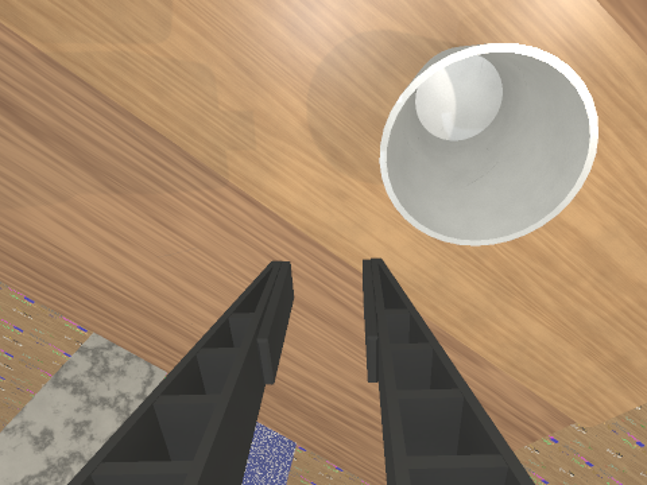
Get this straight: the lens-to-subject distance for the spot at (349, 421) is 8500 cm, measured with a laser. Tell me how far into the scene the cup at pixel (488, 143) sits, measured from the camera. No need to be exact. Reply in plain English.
Approximately 24 cm.
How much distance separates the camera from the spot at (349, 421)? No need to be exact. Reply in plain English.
About 47 cm, going by the photo. Is 8500 cm a typo?
